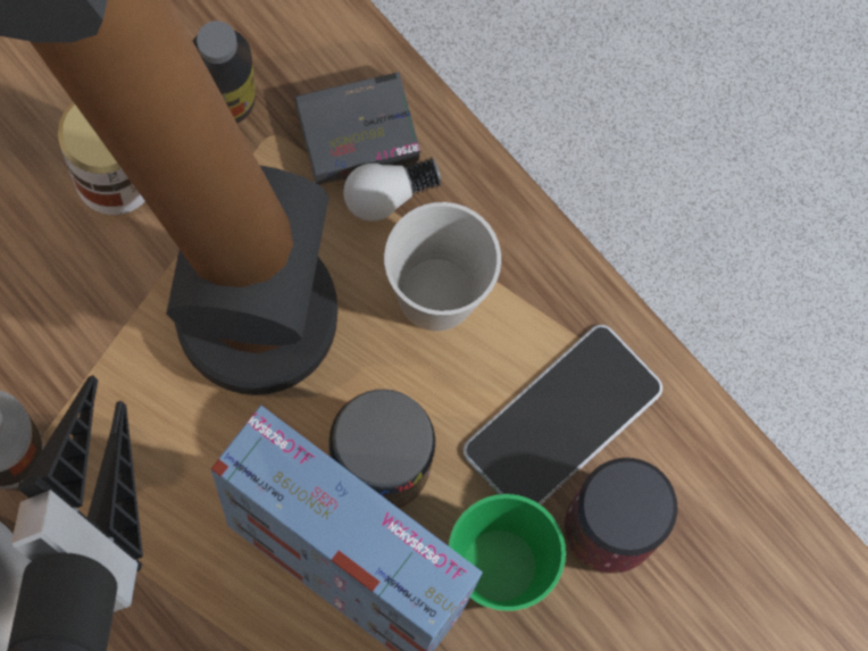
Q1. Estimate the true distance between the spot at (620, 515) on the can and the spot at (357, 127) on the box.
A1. Roughly 39 centimetres

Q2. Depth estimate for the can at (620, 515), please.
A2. Roughly 170 centimetres

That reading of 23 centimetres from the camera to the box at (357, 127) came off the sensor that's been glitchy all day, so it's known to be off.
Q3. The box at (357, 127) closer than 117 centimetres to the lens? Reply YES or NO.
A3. NO

